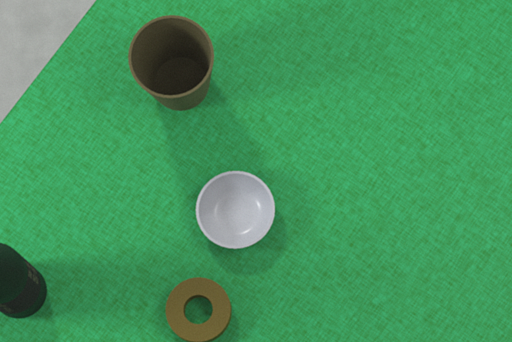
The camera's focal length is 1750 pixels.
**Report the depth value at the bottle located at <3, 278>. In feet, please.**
5.7 feet

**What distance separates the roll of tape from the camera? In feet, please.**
6.2 feet

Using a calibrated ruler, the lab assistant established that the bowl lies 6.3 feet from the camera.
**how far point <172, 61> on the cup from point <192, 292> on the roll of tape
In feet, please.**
0.9 feet

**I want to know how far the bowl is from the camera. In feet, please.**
6.3 feet

